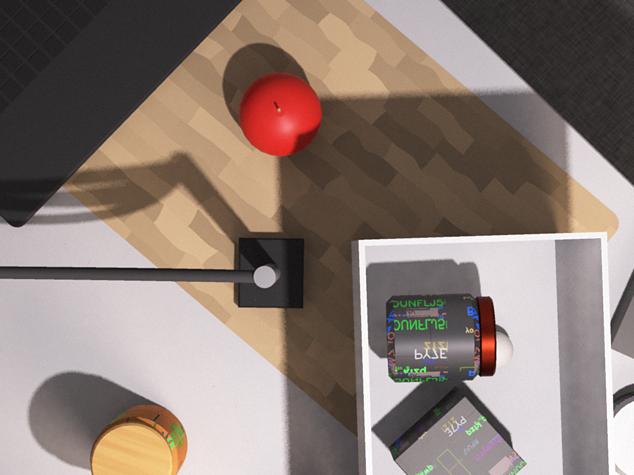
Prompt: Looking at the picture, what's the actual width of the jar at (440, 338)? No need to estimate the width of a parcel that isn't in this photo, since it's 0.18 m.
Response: 0.1 m

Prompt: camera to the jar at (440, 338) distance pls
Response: 1.25 m

